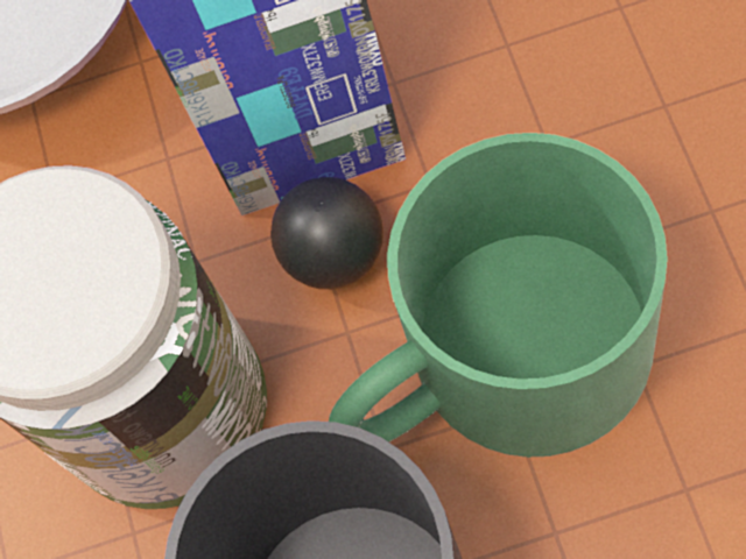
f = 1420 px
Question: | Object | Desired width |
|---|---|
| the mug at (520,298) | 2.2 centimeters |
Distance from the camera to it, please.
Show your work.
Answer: Physical size ≈ 8.9 cm
Edge pixels: (388, 259), (654, 349)
Apparent size = √((654 - 388)² + (349 - 259)²) = 281 px
Distance = focal length · physical size / apparent size = 1420 · 8.9 / 281 = 45.0 cm
